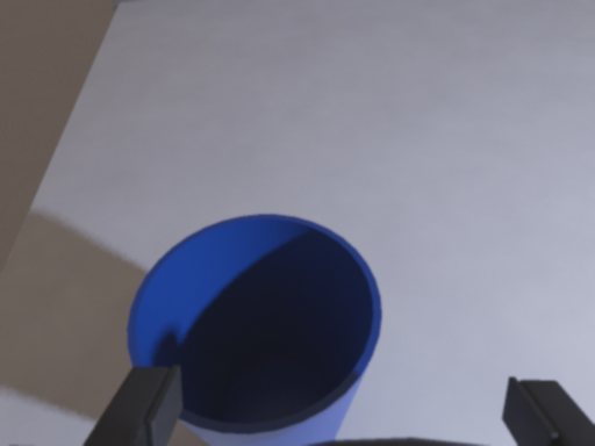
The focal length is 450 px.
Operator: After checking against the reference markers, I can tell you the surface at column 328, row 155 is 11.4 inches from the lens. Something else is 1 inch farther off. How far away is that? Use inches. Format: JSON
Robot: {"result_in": 12.4}
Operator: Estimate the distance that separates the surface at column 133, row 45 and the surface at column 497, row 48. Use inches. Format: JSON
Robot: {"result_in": 12.7}
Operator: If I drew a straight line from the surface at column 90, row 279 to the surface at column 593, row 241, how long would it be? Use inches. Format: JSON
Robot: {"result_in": 10.1}
